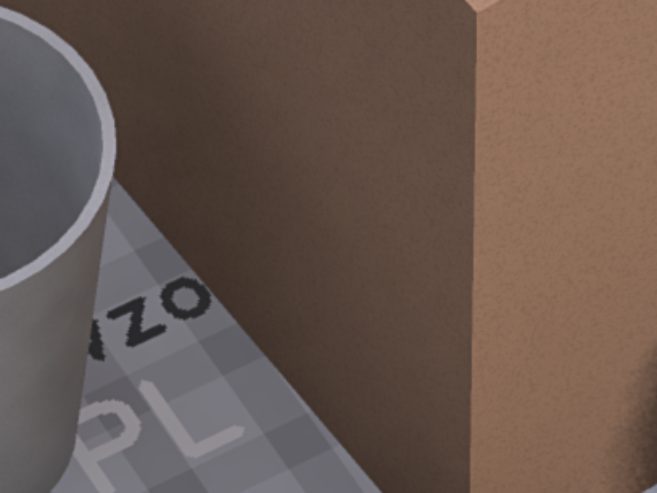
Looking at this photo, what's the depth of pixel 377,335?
I'd estimate 1.44 m.
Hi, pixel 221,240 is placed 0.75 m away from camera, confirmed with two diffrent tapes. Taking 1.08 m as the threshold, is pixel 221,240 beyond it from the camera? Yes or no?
no
